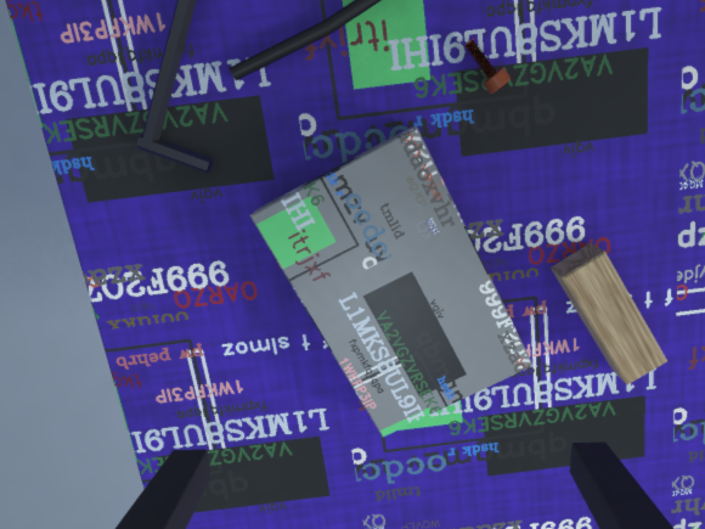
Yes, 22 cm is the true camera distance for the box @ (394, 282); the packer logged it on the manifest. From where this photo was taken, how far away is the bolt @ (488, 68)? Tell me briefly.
The camera is 20.8 cm from the bolt @ (488, 68).
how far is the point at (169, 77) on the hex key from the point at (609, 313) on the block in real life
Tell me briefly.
I get 21.3 cm.
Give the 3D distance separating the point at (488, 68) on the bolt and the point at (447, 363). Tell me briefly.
I get 12.7 cm.
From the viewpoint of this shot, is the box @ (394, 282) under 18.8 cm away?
no
